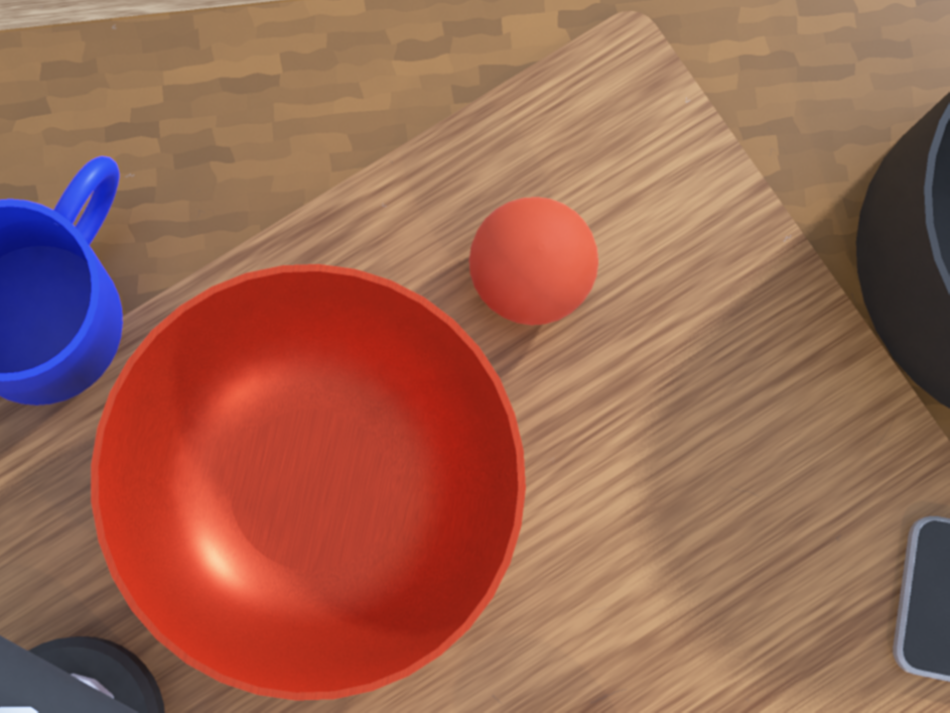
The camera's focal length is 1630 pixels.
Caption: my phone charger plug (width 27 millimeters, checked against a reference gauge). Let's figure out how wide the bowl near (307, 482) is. Roughly 177 millimeters
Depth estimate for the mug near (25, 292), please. Roughly 748 millimeters
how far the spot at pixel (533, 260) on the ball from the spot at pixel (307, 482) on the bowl Roughly 142 millimeters
